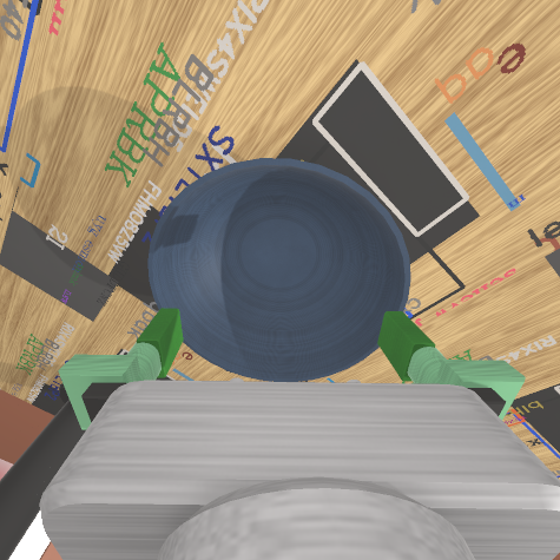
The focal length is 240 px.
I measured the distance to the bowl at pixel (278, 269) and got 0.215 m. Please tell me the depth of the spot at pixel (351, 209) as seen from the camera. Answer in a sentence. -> The distance from the camera to the spot at pixel (351, 209) is 0.155 m.
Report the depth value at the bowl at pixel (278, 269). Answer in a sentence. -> Measured from the camera, the bowl at pixel (278, 269) is 0.215 m away.
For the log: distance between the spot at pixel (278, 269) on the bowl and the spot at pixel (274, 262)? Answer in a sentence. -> In the real scene, the spot at pixel (278, 269) on the bowl and the spot at pixel (274, 262) are separated by 0.008 m, point to point.
